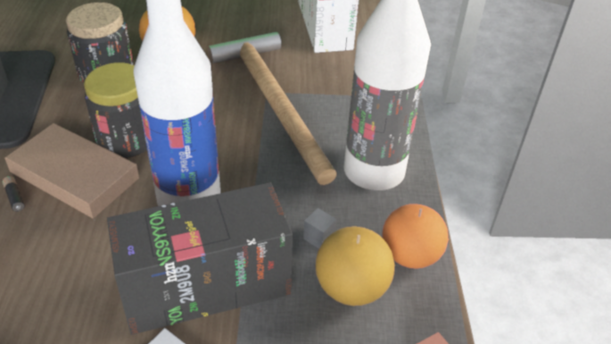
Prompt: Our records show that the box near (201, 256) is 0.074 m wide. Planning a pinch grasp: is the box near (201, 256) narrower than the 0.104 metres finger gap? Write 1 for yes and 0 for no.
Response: 1

